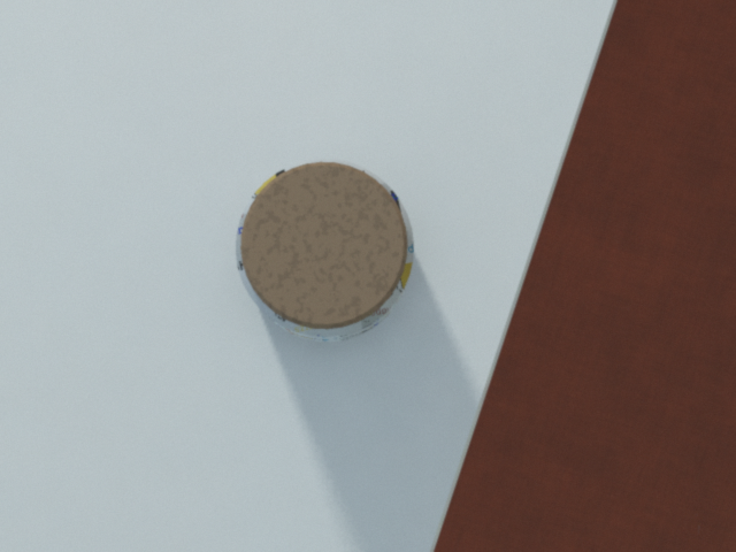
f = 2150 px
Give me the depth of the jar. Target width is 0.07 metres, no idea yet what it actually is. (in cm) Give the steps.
True span ≈ 8.7 cm
Edges: (262, 185), (389, 312)
Span in pixels = √((389 - 262)² + (312 - 185)²) = 180 px
Distance from the camera = focal length · true span / span in pixels = 2150 · 8.7 / 180 = 103.9 cm
